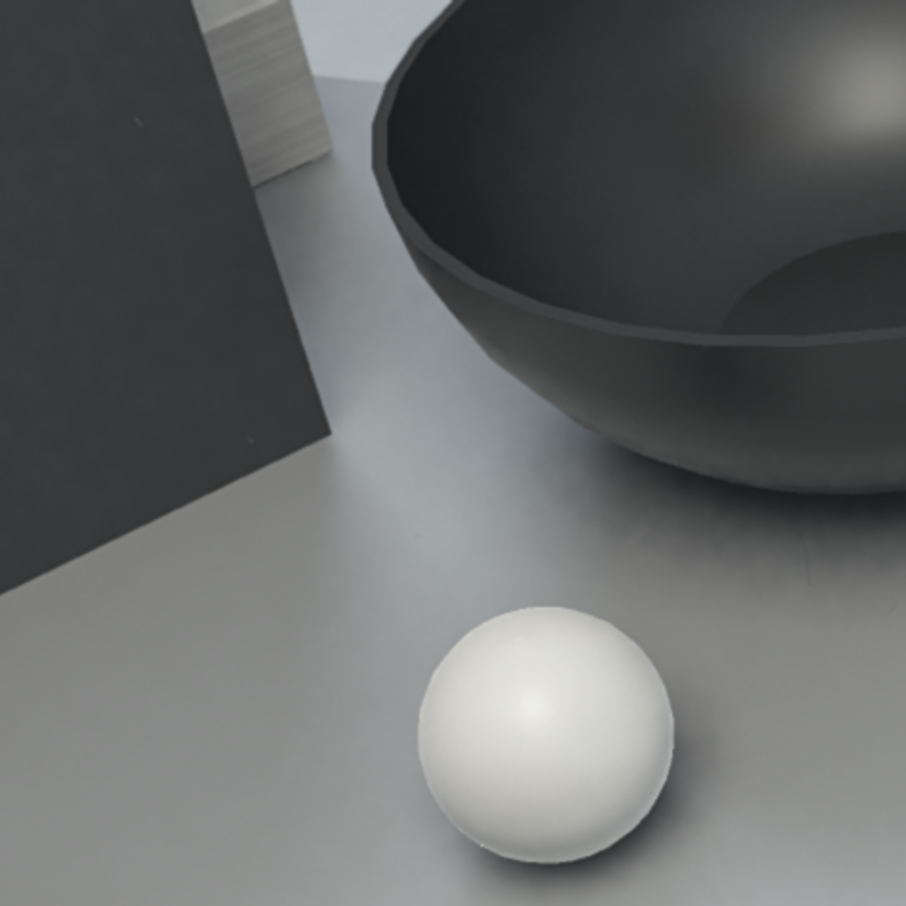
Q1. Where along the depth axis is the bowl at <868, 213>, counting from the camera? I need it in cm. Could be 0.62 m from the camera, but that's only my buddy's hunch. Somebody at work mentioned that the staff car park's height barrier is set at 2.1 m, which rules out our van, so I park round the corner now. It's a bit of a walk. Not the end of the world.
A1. Roughly 52.8 centimeters.

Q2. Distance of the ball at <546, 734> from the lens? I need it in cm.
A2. Roughly 37.1 centimeters.

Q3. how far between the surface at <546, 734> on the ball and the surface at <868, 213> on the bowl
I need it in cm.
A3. Roughly 20 centimeters.

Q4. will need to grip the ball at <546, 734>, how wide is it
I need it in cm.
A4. Roughly 4.2 centimeters.

